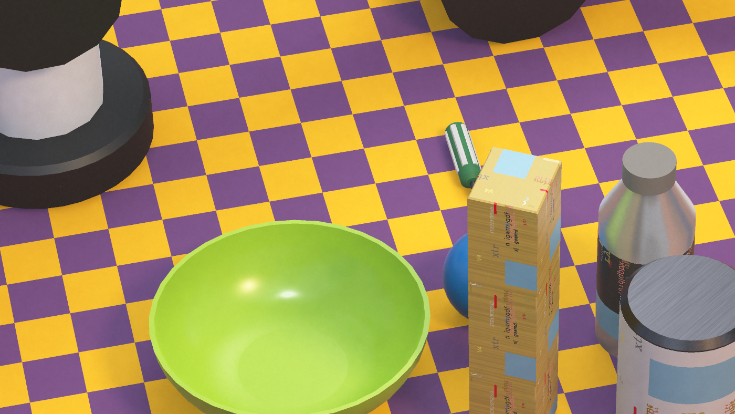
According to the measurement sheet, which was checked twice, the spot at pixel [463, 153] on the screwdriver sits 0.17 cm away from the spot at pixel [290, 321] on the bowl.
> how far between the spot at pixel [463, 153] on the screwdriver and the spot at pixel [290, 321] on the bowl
That 0.17 cm doesn't fit this picture. I'd estimate 0.17 m.
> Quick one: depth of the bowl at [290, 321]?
Approximately 1.85 m
